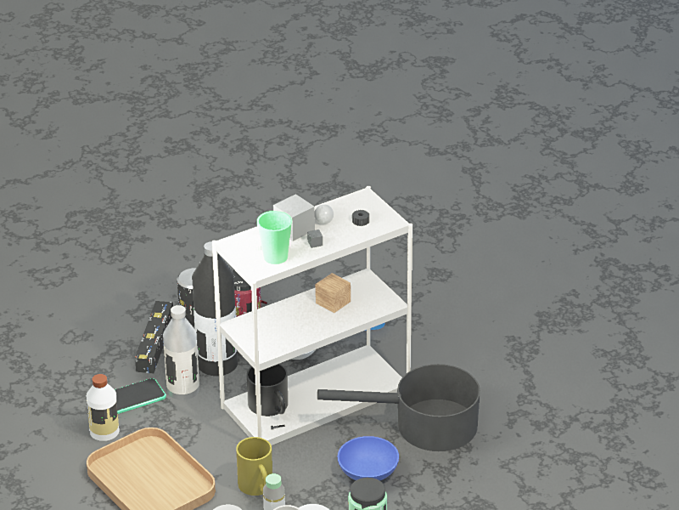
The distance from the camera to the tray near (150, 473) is 4.43 m.
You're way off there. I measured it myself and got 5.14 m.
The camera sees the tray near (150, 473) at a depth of 5.14 m.
